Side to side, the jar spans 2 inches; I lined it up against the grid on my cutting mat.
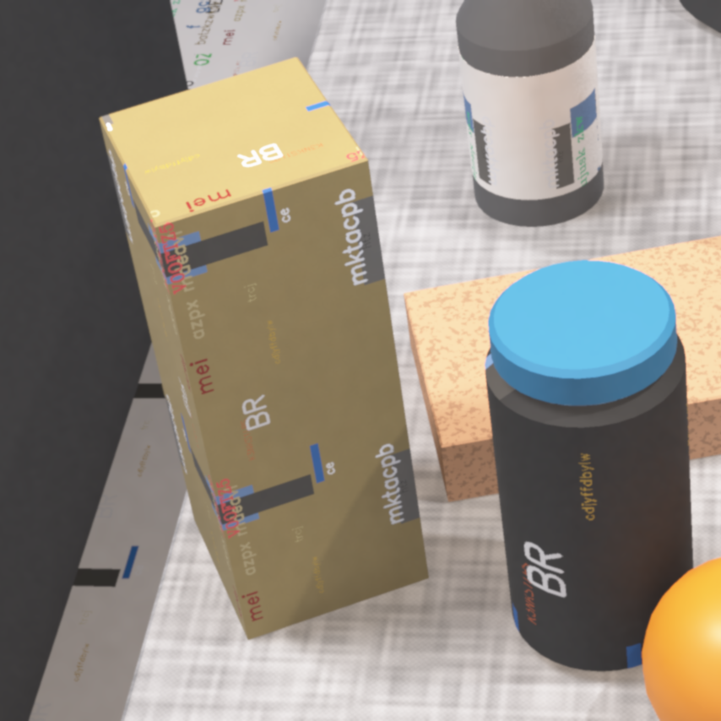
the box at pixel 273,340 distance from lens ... 22.8 inches
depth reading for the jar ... 21.8 inches
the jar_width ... 2 inches
